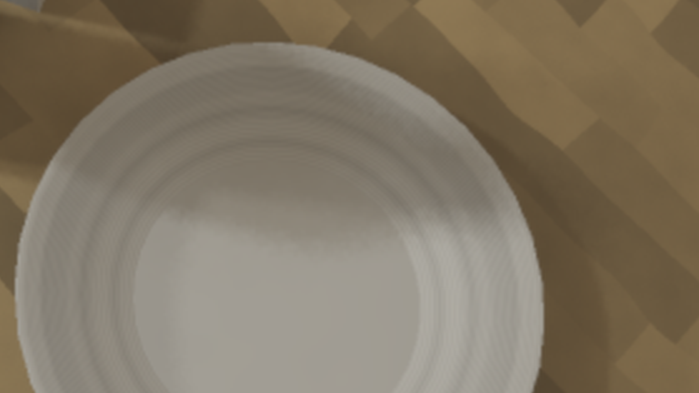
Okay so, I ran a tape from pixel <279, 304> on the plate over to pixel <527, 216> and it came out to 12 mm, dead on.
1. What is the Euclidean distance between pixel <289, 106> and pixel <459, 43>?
roughly 9.1 centimeters
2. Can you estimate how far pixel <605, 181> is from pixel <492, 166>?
roughly 6.6 centimeters
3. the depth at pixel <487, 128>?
roughly 46.5 centimeters
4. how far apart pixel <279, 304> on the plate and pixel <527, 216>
12 mm can't be right. It looks like about 11.5 centimeters.
